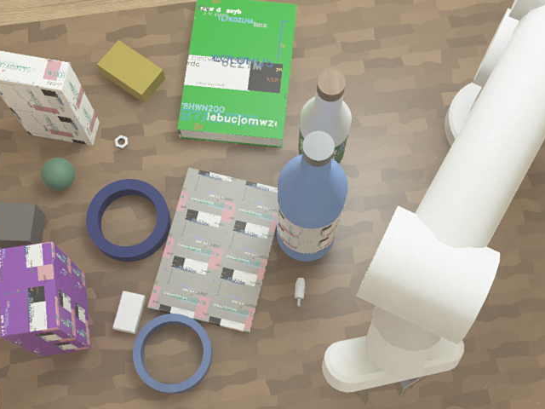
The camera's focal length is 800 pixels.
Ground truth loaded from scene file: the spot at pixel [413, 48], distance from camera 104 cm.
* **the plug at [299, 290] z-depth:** 93 cm
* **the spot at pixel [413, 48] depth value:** 104 cm
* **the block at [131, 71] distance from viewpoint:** 100 cm
